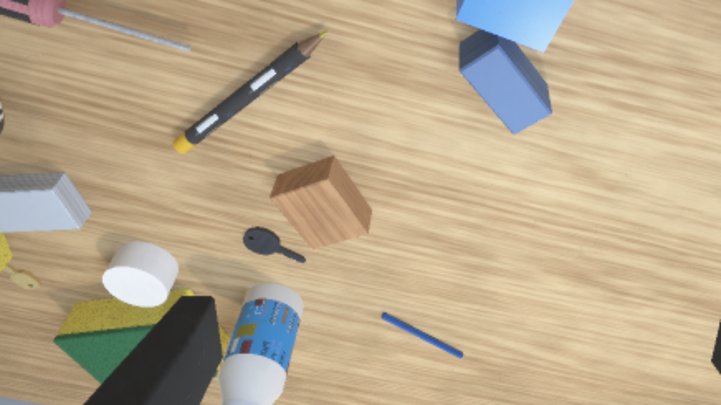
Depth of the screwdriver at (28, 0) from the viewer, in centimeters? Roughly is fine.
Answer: 32
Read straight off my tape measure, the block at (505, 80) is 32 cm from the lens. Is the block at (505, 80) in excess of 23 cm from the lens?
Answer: Yep
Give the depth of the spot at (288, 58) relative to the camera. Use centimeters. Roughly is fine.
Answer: 36
